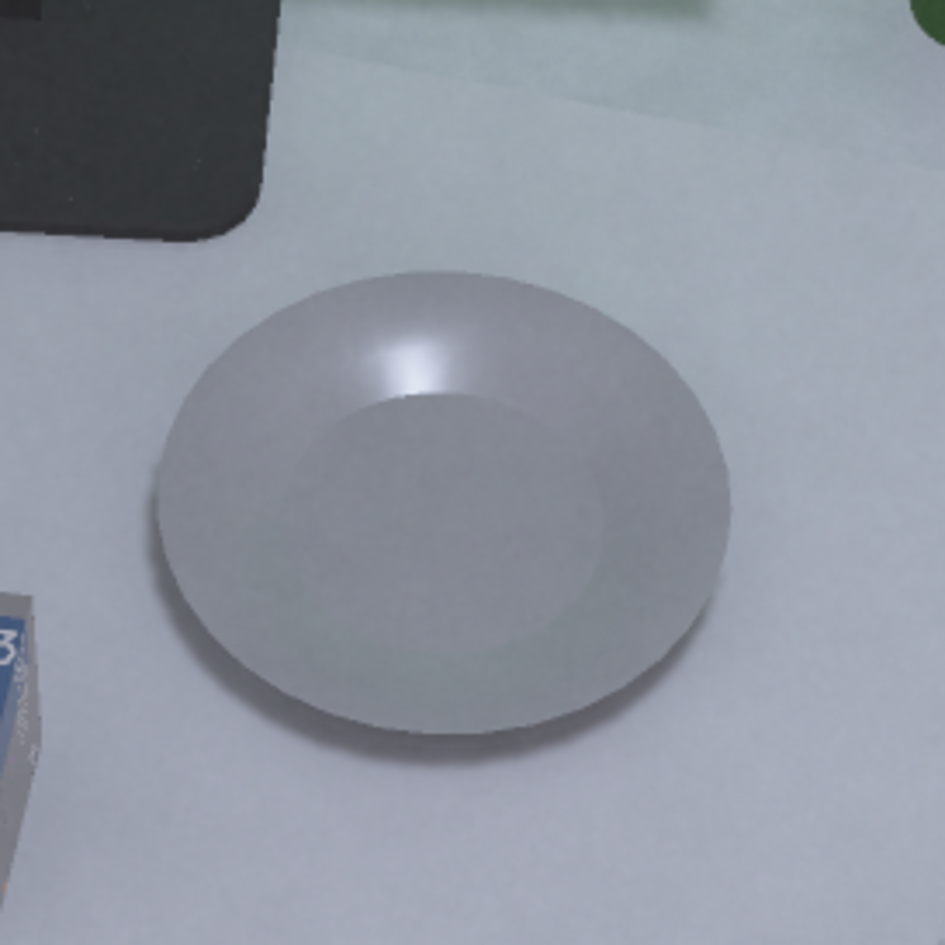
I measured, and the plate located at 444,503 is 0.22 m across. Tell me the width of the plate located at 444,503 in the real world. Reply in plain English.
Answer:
0.22 m, going by the figure you gave.
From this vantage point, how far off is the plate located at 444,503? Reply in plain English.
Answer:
The camera is 1.84 m from the plate located at 444,503.
